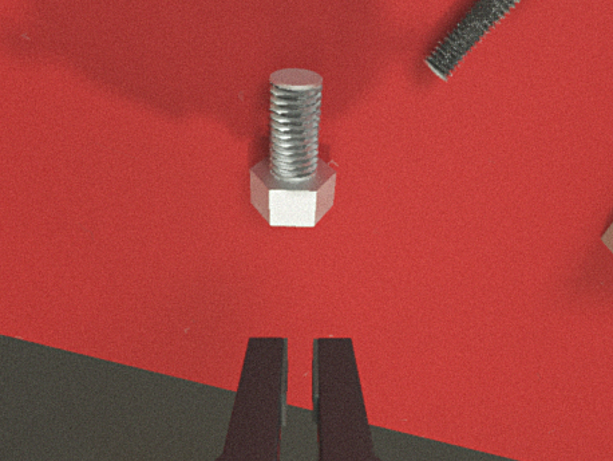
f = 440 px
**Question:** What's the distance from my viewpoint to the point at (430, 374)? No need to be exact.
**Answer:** ~24 centimetres.

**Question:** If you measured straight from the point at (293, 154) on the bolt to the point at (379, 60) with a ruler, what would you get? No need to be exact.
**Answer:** ~4 centimetres.

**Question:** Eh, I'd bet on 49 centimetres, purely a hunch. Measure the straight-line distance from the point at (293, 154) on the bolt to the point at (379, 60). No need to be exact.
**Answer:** ~4 centimetres.

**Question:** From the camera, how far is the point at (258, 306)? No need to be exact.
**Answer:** ~21 centimetres.

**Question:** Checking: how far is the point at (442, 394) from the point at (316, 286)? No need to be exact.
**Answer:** ~12 centimetres.

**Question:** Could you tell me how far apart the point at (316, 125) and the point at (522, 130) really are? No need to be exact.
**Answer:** ~7 centimetres.

